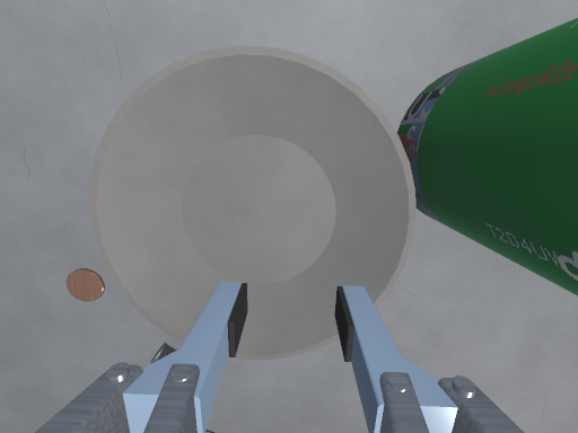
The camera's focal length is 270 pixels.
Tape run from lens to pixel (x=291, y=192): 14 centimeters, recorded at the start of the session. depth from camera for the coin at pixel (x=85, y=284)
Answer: The depth is 15.5 centimeters.
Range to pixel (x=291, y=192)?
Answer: Using the given value, 14 centimeters.
